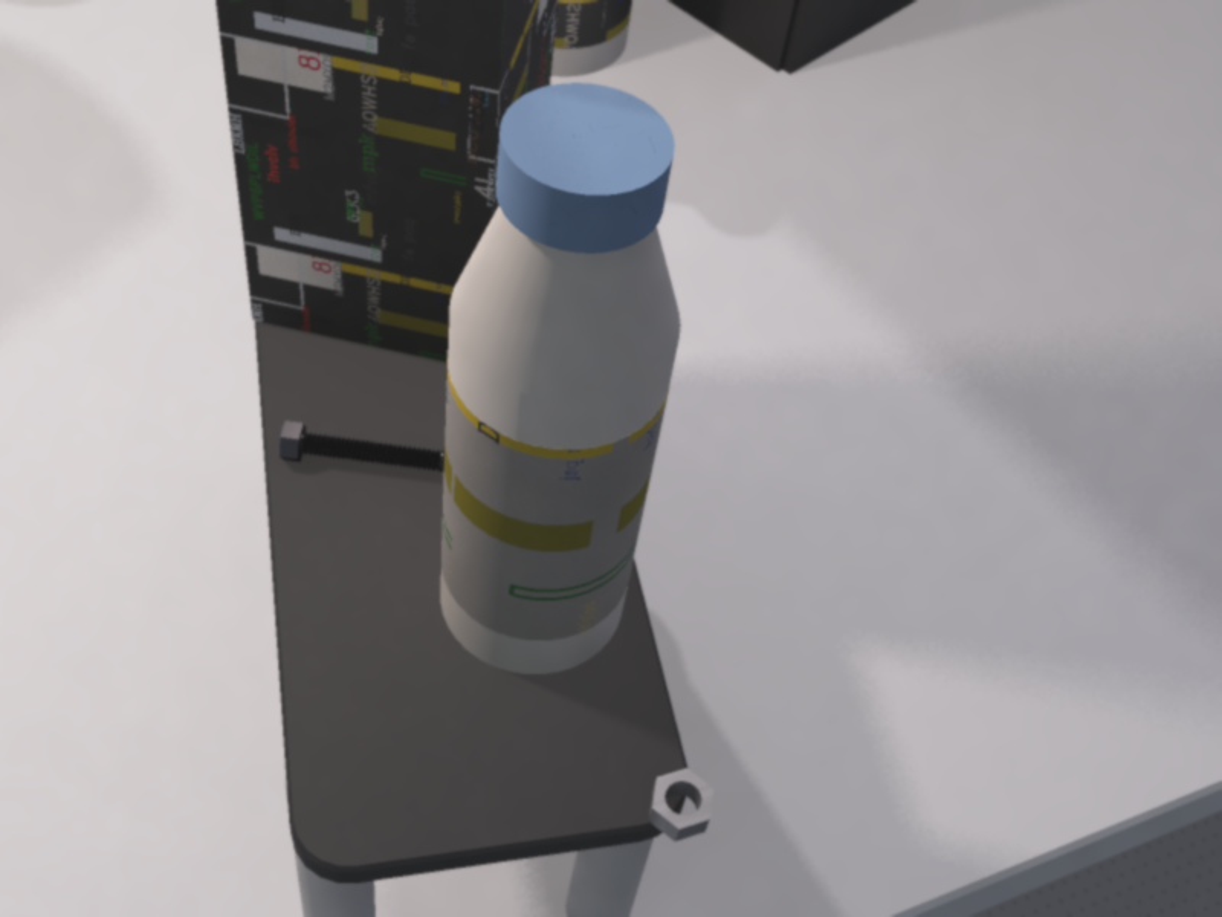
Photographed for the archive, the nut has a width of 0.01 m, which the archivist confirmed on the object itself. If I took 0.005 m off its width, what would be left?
0.005 m
